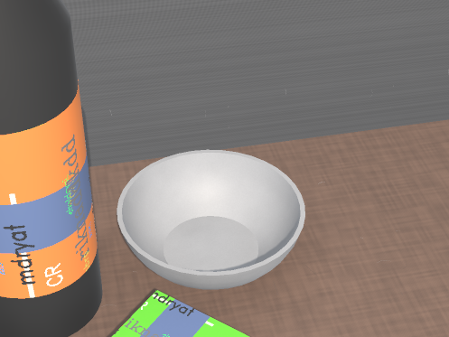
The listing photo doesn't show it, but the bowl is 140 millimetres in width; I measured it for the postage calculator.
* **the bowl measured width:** 140 millimetres.
